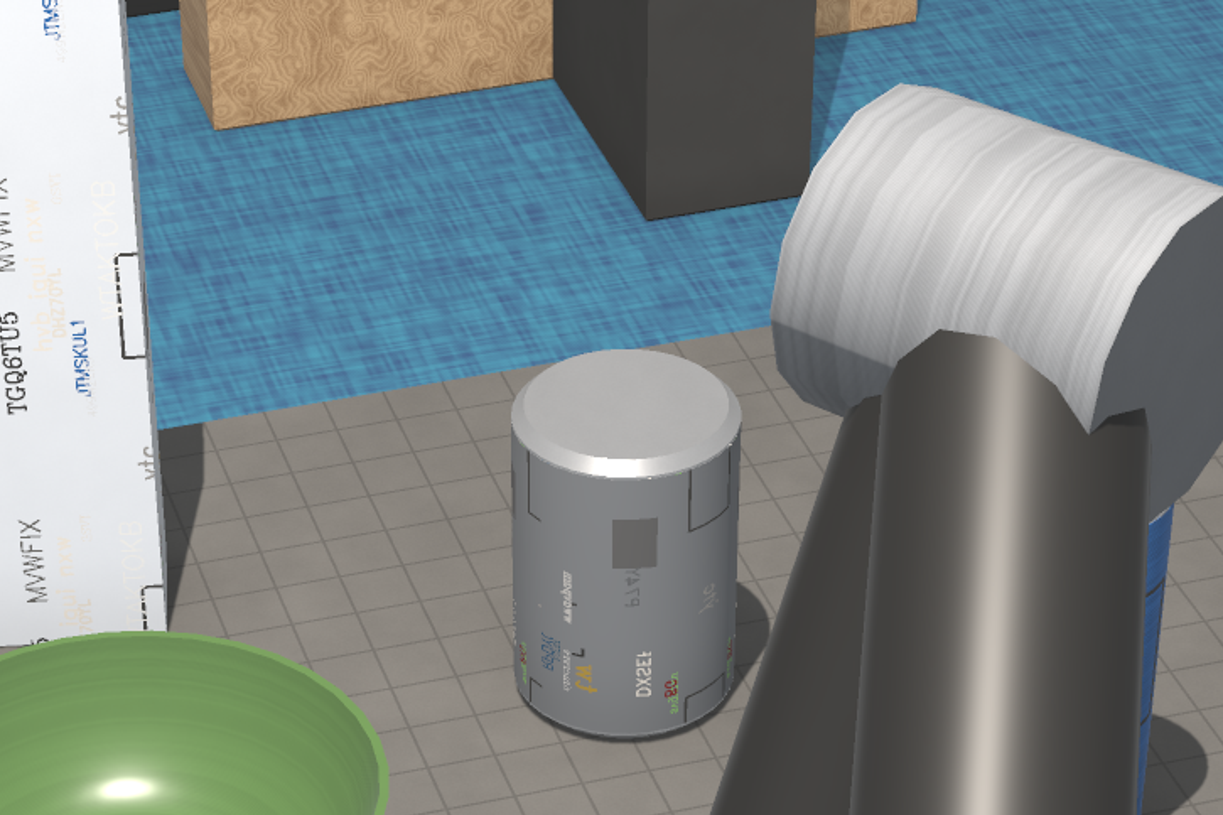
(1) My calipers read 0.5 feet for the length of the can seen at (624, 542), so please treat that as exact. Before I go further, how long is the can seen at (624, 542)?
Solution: 0.5 feet
